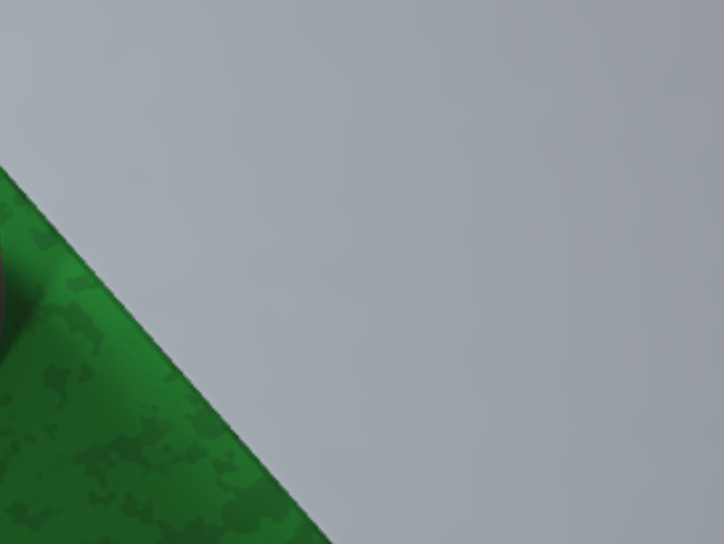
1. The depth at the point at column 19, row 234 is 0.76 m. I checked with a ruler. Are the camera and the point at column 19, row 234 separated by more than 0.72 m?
Yes.
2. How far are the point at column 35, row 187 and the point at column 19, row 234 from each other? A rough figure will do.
Straight line: 0.99 m.
